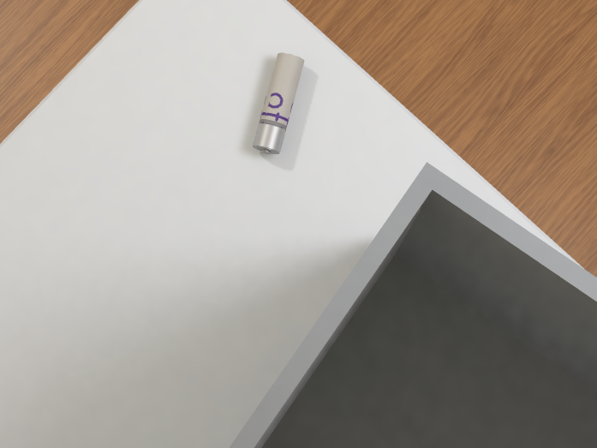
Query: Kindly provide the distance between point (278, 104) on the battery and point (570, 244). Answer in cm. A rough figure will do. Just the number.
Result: 69
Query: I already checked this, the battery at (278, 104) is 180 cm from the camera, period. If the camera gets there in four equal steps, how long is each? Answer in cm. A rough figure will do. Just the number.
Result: 45
